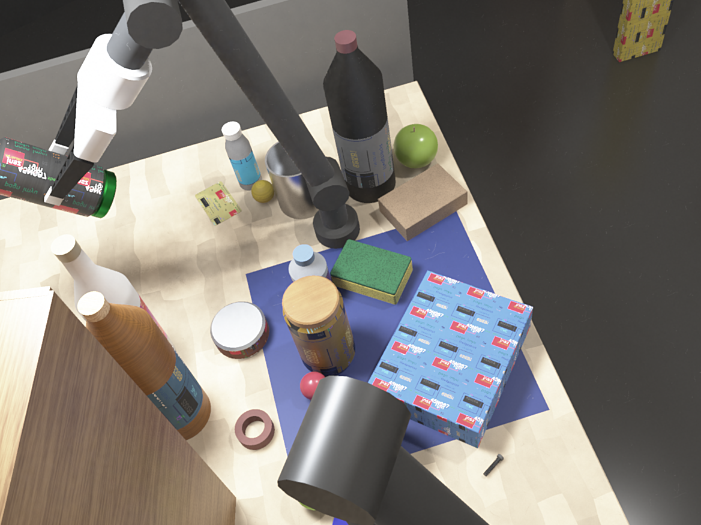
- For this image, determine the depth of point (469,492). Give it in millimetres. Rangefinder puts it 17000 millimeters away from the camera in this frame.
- I think there's been a mix-up: it looks like 945 millimeters, not 17000 millimeters.
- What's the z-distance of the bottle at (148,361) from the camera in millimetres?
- The camera is 867 millimeters from the bottle at (148,361).
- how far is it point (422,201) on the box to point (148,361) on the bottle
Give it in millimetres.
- It comes to 519 millimeters.
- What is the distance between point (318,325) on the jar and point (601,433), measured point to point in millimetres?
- It comes to 1153 millimeters.
